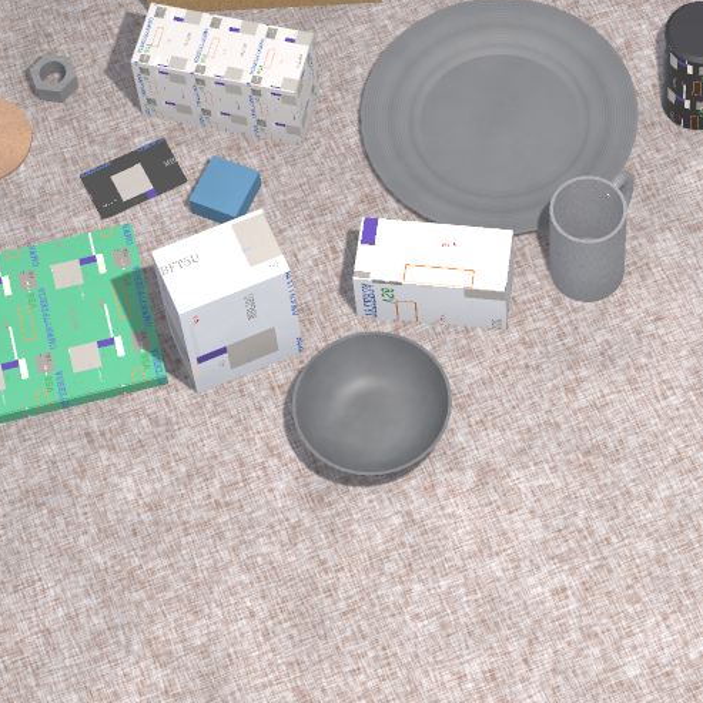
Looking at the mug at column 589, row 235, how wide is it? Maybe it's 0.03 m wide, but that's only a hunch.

0.06 m

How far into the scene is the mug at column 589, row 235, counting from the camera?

2.68 m

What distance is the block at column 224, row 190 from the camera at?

2.69 m

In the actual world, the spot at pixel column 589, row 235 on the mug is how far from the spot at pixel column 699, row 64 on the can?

0.18 m

